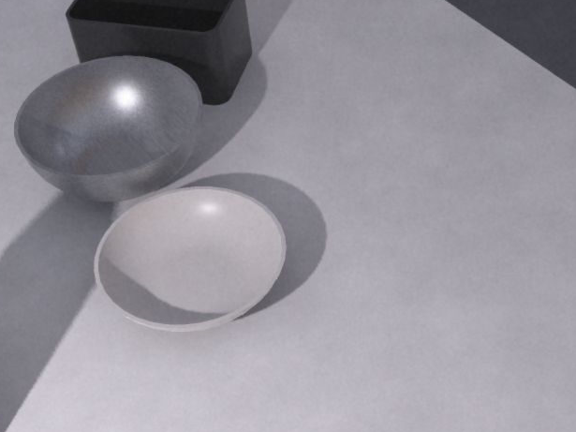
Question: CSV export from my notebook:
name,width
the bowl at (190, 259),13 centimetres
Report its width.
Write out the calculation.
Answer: True span = 13.0 cm (from the question)
So the width is 13.0 cm.
